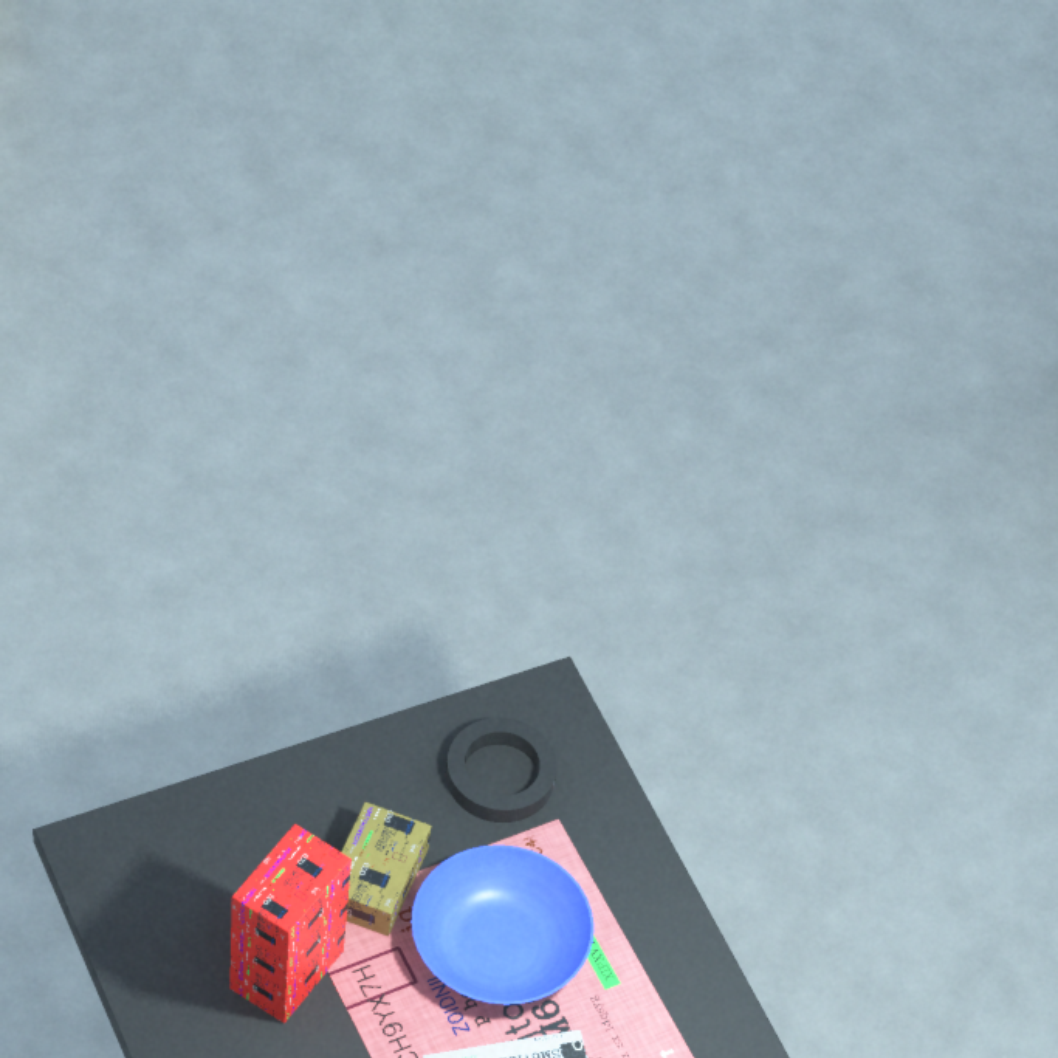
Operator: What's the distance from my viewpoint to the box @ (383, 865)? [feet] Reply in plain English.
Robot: Depth: 9.2 feet.
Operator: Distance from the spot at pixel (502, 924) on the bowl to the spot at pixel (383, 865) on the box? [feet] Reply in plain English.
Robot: I'd say 0.4 feet.
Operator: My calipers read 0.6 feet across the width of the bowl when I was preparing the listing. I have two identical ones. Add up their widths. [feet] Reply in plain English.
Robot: Going by the figure you gave, it's 1.2 feet.
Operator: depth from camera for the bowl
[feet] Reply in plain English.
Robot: Depth: 9.8 feet.
